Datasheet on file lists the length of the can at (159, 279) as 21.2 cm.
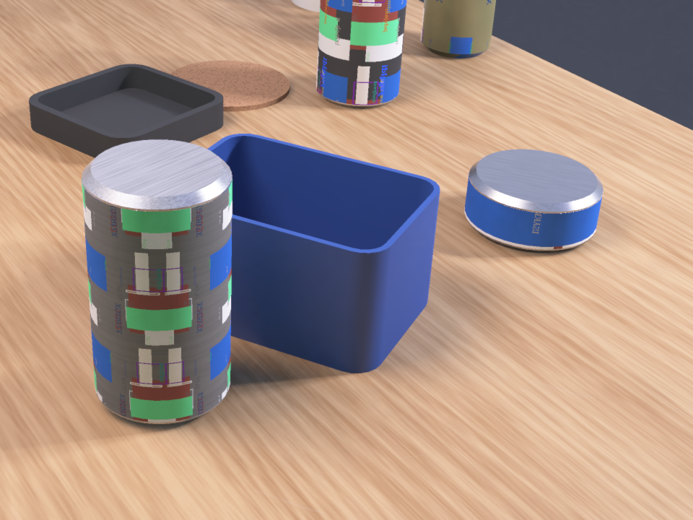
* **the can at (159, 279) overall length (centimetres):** 21.2
